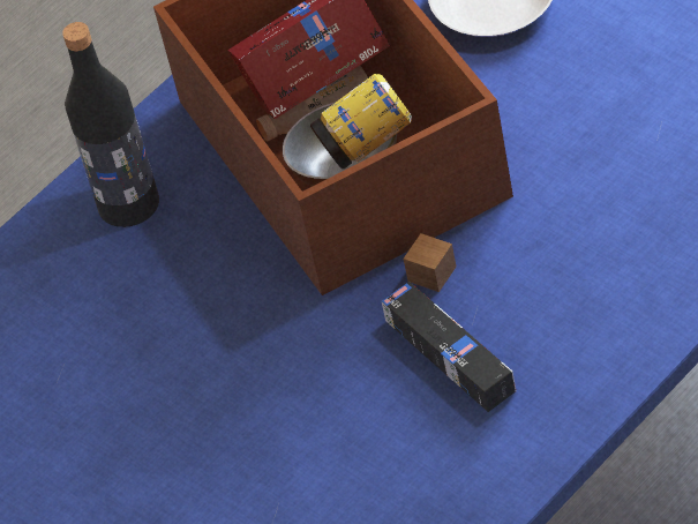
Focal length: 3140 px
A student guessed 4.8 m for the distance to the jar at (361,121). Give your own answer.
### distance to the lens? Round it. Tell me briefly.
Estimated at 3.6 m.

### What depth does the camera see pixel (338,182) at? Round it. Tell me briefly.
About 3.5 m.

